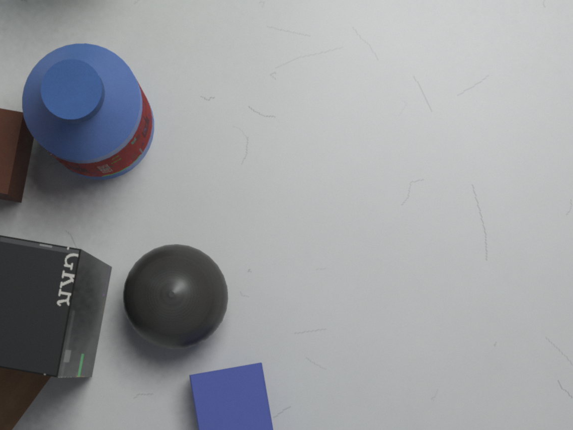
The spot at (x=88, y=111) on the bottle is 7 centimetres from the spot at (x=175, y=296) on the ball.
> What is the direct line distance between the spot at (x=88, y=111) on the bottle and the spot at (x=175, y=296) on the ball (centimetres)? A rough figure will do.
7 centimetres.
